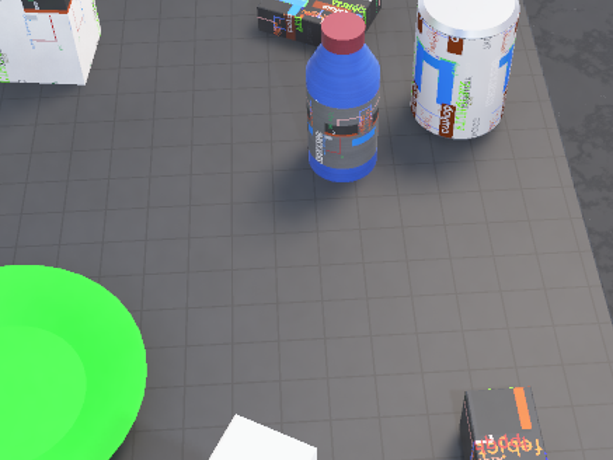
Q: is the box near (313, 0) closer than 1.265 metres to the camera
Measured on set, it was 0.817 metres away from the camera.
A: yes
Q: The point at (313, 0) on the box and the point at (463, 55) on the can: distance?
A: 0.171 metres
